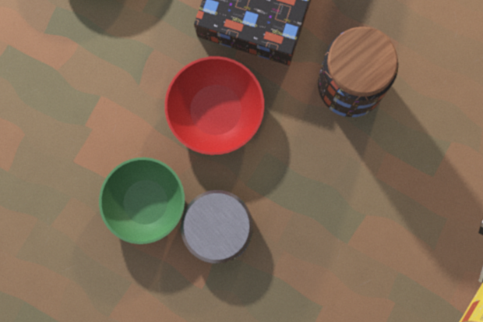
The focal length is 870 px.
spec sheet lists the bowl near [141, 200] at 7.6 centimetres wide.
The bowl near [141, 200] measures 7.6 centimetres across.
